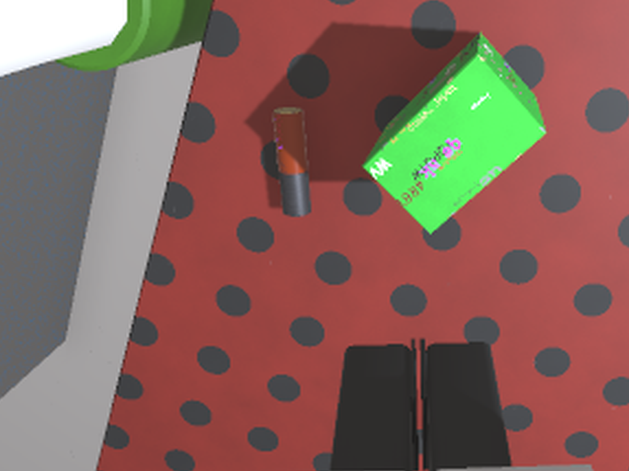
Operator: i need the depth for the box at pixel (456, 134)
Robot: Approx. 30.9 cm.
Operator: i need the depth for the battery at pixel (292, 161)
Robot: Approx. 41.5 cm.
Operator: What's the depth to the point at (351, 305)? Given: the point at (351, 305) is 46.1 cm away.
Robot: 46.1 cm.
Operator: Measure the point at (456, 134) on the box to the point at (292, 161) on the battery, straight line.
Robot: Approx. 13.2 cm.
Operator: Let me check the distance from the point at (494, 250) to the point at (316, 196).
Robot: Approx. 12.2 cm.
